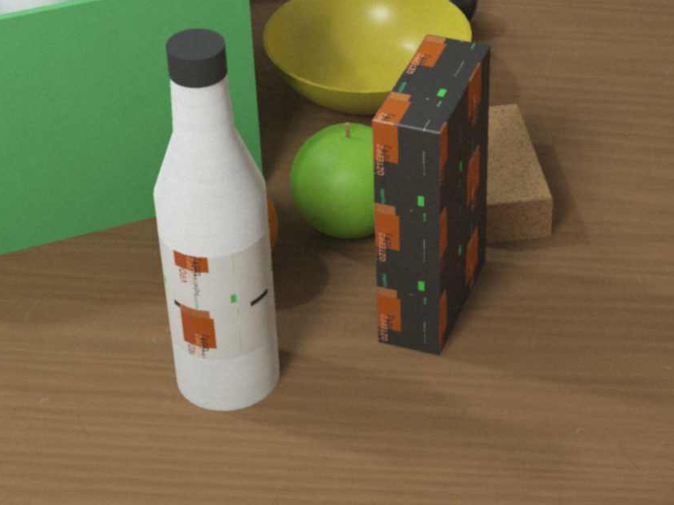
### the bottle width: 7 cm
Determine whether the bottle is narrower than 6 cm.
Nope.

